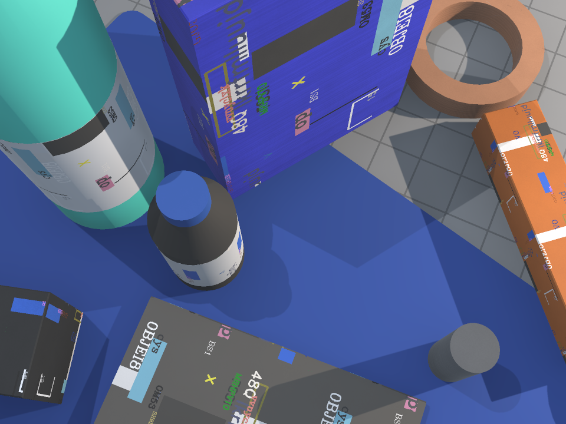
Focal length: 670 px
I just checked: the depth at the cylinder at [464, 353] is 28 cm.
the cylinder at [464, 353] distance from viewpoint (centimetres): 28
